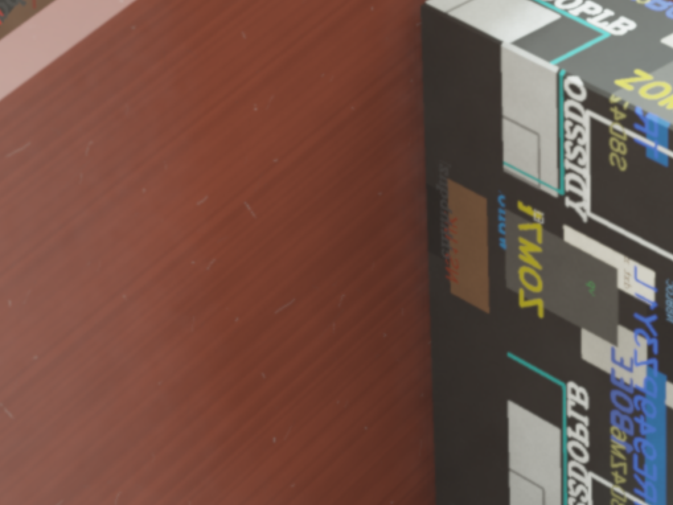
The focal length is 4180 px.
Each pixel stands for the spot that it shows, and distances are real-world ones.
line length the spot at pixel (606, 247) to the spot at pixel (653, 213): 21 mm
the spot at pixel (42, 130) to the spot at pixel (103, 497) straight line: 94 mm
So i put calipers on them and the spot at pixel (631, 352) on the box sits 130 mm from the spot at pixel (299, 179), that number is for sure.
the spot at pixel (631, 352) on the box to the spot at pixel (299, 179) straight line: 130 mm
